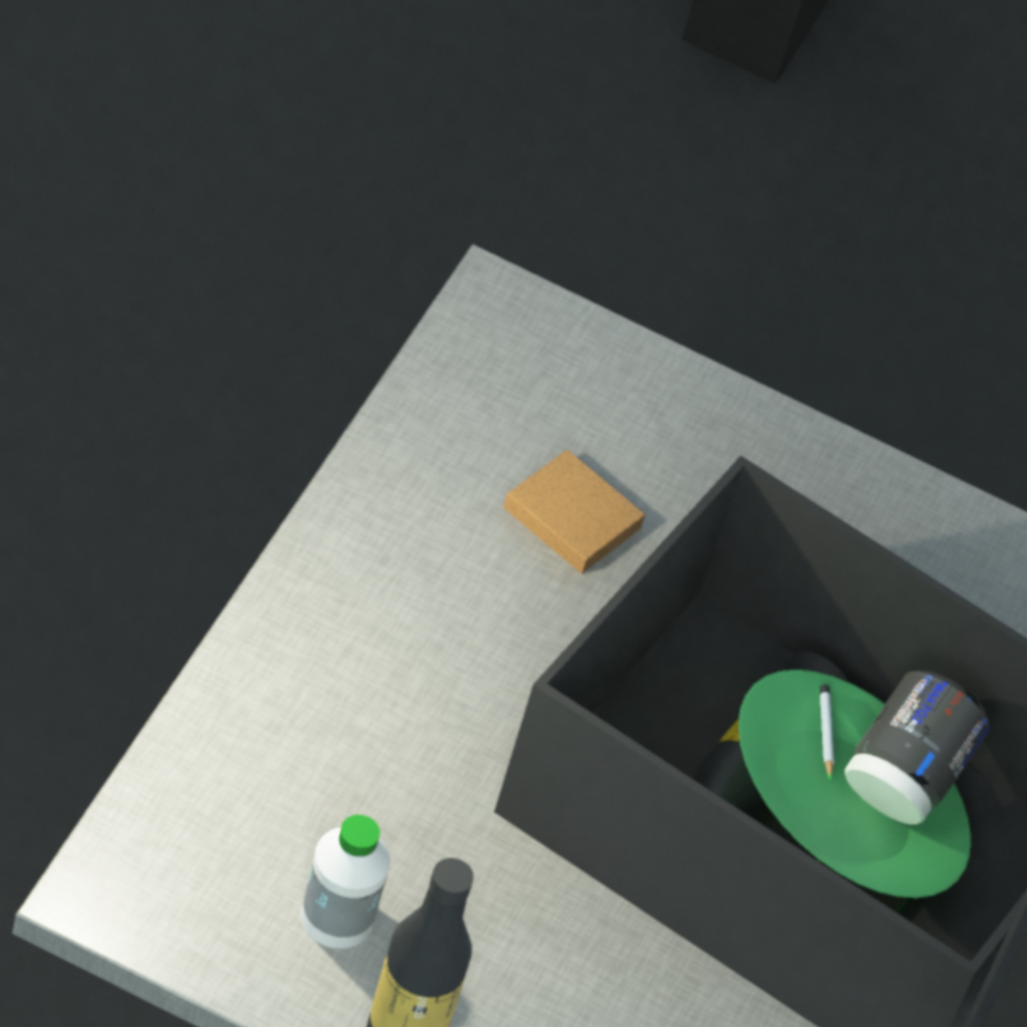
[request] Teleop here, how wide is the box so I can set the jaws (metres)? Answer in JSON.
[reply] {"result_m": 0.09}
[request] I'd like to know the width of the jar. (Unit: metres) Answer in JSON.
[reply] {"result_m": 0.08}
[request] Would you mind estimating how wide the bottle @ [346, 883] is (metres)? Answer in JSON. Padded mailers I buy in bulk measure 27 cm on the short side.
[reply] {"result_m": 0.05}
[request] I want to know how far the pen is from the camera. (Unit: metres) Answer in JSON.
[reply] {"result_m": 3.92}
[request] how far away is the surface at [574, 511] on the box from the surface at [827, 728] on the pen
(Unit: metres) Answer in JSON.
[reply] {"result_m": 0.3}
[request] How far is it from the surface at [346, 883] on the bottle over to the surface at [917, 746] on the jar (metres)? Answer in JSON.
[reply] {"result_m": 0.46}
